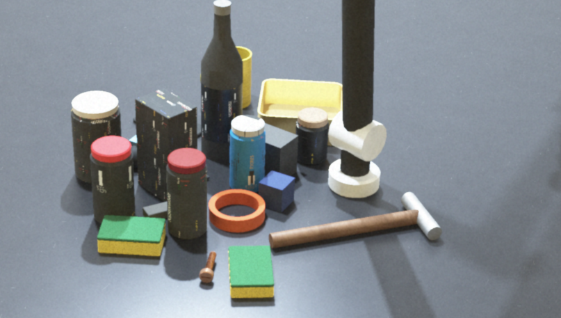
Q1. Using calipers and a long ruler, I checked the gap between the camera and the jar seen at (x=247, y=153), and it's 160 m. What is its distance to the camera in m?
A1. It looks closer to 1.96 m, so I'd double-check that 160 m.

